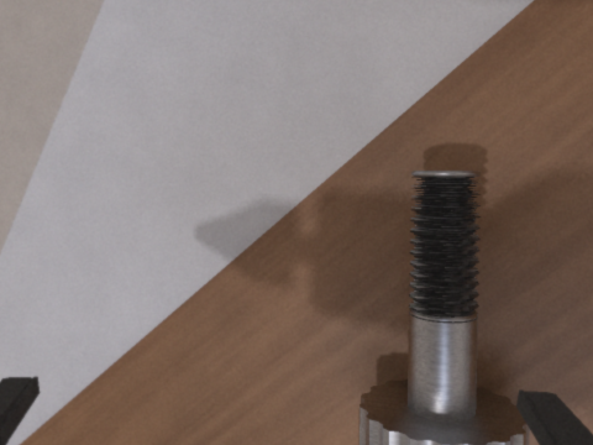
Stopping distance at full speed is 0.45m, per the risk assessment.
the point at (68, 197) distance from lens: 0.24m.
